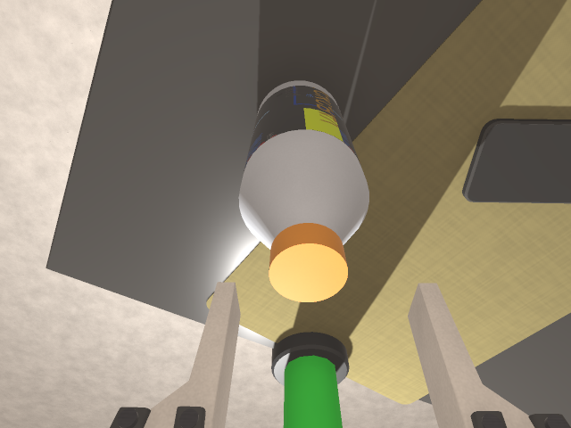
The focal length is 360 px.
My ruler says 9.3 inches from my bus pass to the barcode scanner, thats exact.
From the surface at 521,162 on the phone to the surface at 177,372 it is 66.8 inches.
